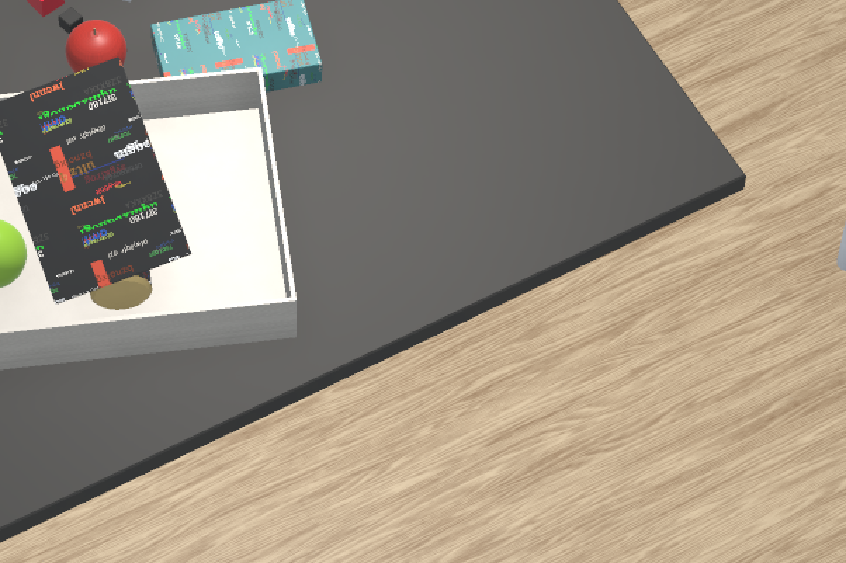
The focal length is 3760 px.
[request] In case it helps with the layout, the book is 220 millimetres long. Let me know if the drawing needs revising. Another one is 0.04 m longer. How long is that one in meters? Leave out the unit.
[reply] 0.26
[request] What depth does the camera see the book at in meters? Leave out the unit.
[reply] 3.93
